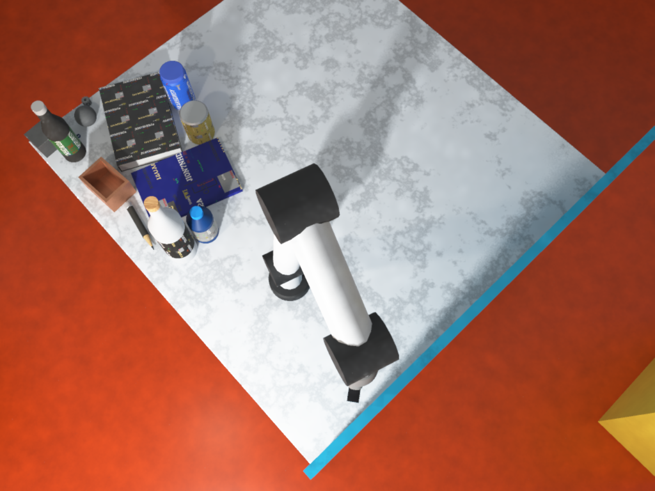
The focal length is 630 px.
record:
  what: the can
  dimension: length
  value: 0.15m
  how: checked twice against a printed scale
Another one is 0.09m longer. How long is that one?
0.24m

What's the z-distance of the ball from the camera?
around 2.17m

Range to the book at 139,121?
around 2.18m

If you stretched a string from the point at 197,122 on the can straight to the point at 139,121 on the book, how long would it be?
around 0.25m

